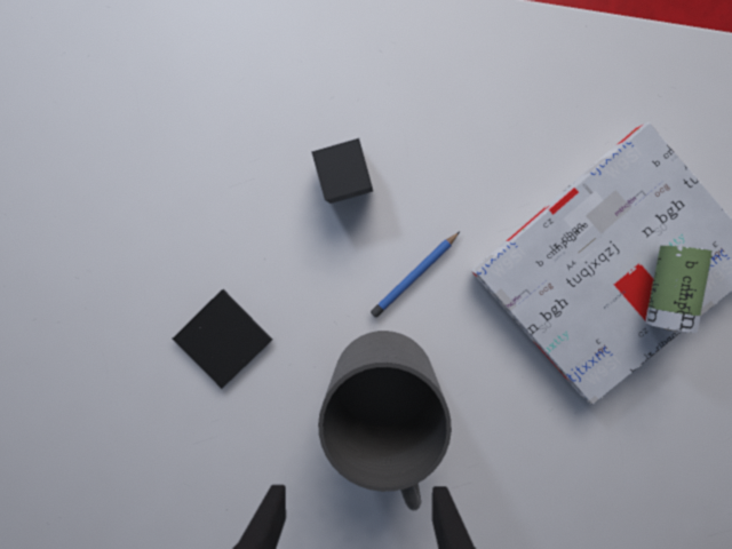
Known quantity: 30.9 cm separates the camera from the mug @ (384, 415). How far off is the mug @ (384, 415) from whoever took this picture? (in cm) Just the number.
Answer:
30.9
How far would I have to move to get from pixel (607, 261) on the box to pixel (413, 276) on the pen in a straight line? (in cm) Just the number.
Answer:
11.8
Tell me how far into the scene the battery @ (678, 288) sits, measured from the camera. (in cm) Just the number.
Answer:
26
